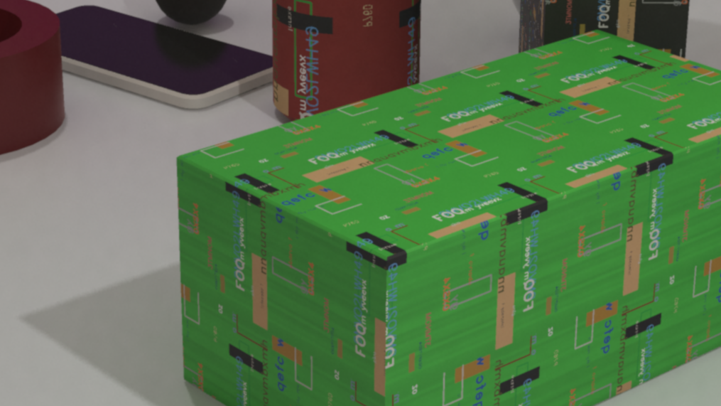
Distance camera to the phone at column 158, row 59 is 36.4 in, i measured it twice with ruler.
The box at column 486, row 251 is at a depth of 22.8 in.
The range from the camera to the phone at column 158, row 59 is 36.4 in.
